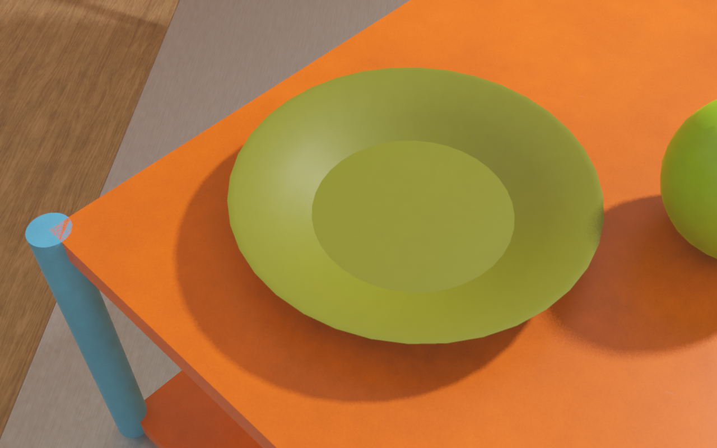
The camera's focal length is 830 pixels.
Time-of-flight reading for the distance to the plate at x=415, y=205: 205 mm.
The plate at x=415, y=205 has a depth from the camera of 205 mm.
